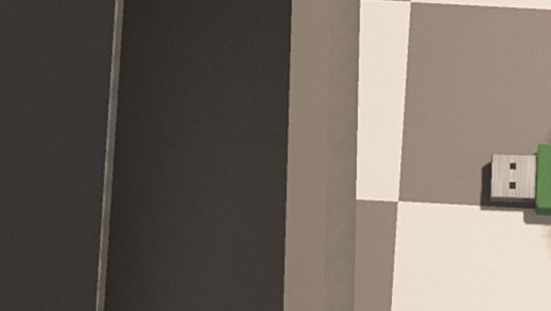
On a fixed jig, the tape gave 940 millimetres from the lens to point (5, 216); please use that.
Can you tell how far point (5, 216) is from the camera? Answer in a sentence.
The distance between the lens and point (5, 216) is 940 millimetres.

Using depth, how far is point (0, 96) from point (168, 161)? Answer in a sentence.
The segment joining point (0, 96) and point (168, 161) has a length of 95 millimetres.

